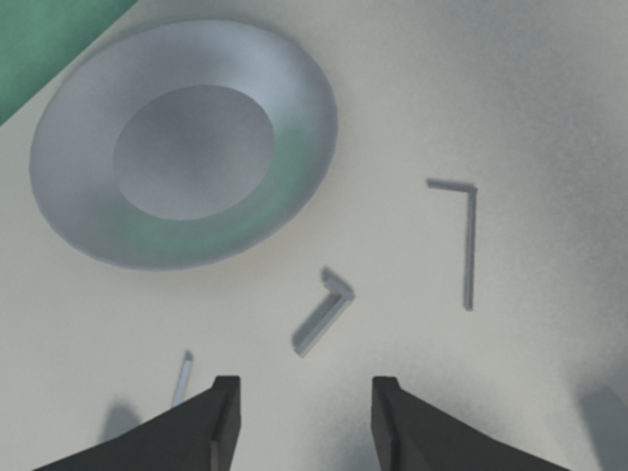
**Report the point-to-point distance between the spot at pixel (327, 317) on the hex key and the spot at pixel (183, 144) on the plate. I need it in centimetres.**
13.2 cm.

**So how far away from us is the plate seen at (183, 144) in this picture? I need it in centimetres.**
26.8 cm.

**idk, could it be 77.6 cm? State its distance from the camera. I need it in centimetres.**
26.8 cm.

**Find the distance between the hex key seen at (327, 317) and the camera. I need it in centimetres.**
21.8 cm.

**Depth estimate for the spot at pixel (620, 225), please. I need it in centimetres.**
23.5 cm.

